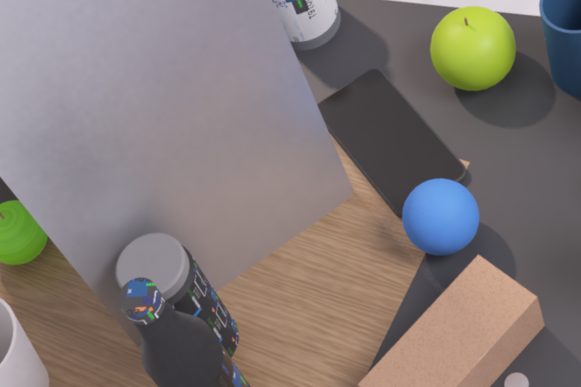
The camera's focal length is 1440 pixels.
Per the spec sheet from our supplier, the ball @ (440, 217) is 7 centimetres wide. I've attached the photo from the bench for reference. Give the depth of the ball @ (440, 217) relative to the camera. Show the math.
True span = 7.0 cm (as stated)
Edge pixels: (413, 190), (467, 243)
Apparent span = sqrt((467 - 413)^2 + (243 - 190)^2) = 76 px
Depth = focal length * true span / apparent span = 1440 * 7.0 / 76 = 132.6 cm
